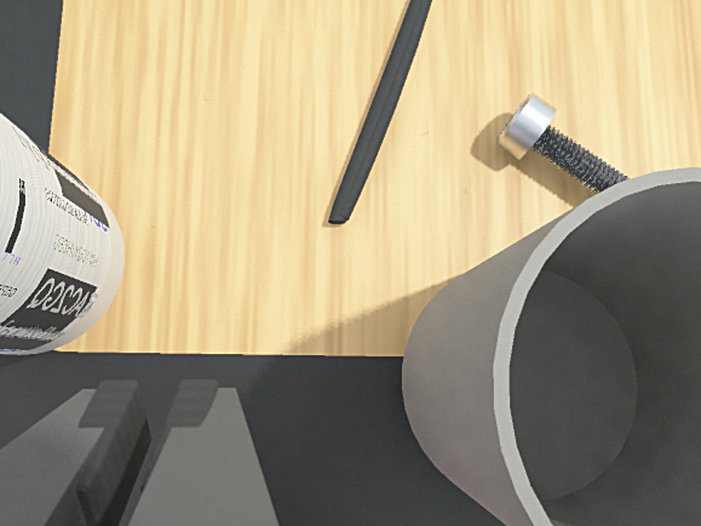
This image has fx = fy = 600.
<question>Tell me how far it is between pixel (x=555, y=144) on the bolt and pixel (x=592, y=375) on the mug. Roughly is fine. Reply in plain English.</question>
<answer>Roughly 0.09 m in a straight line.</answer>
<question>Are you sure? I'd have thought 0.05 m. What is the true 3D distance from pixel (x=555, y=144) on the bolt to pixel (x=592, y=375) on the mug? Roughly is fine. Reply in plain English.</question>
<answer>roughly 0.09 m</answer>
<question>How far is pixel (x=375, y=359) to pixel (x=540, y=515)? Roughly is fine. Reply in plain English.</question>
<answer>About 0.12 m, straight-line.</answer>
